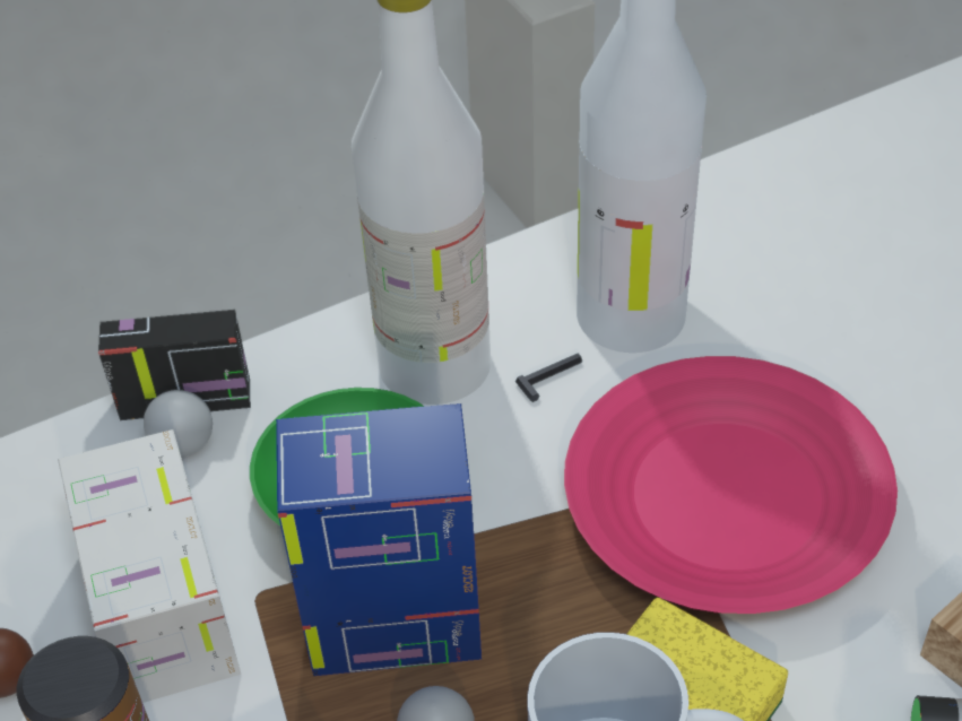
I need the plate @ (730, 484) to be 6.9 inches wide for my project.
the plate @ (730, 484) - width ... 8.1 inches.
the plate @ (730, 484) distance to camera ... 39.6 inches.
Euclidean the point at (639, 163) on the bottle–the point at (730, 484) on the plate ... 8.2 inches.
